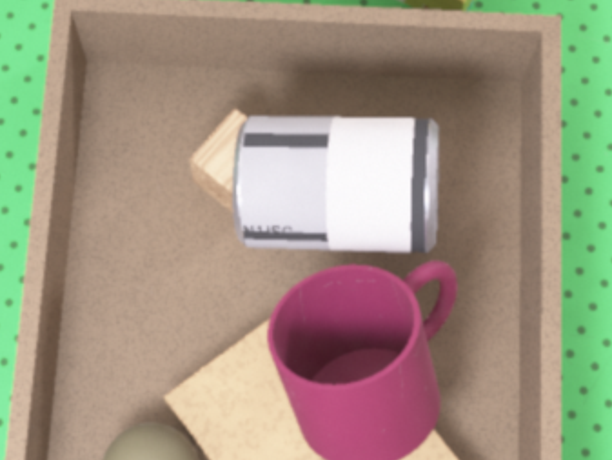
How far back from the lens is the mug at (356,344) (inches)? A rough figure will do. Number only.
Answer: 31
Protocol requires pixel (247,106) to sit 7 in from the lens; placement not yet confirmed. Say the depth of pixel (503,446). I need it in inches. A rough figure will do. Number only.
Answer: 32
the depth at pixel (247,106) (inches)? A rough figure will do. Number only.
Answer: 35
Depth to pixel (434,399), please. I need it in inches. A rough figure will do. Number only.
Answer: 29
